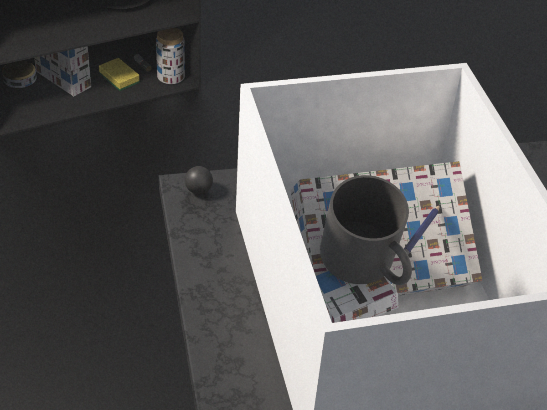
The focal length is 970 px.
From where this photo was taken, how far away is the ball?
135.2 centimetres
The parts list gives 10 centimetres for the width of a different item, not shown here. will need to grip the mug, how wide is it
9.2 centimetres
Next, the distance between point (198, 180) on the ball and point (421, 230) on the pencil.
33.8 centimetres
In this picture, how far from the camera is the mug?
117.9 centimetres
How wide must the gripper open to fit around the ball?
3.9 centimetres
